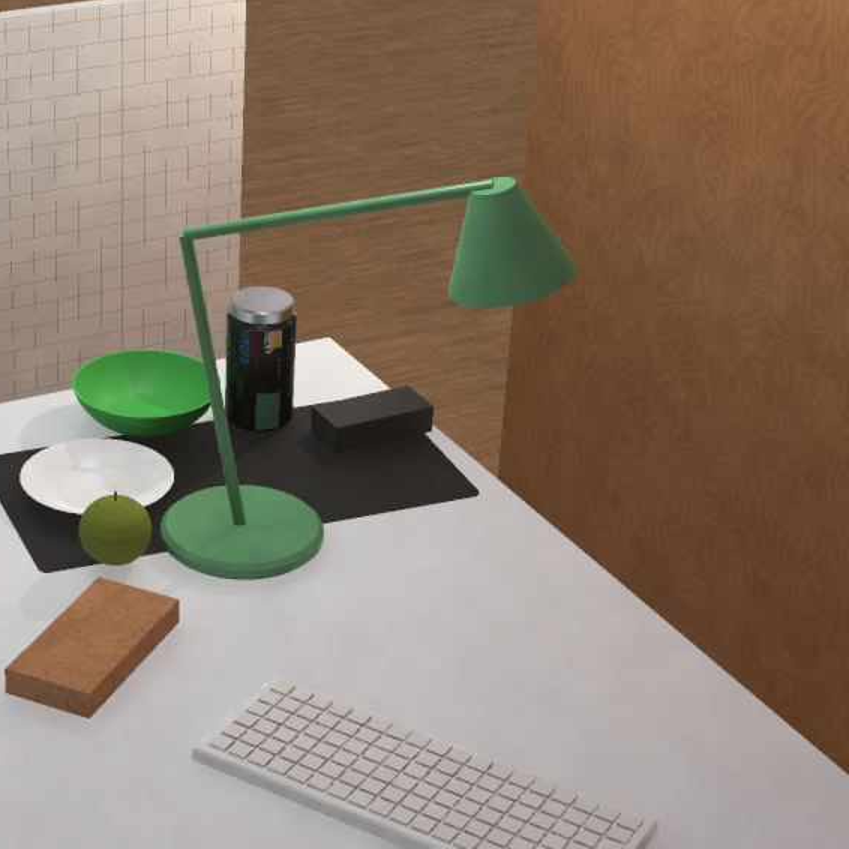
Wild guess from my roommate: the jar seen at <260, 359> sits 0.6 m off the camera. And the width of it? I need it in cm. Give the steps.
Distance ≈ 234.3 cm
Endpoints: (227, 358), (295, 360)
Size in pixels = √((295 − 227)² + (360 − 358)²) = 68 px
Focal length ≈ 2260 px
Physical size = distance × size in pixels / focal length = 234.3 × 68 / 2260 = 7.0 cm
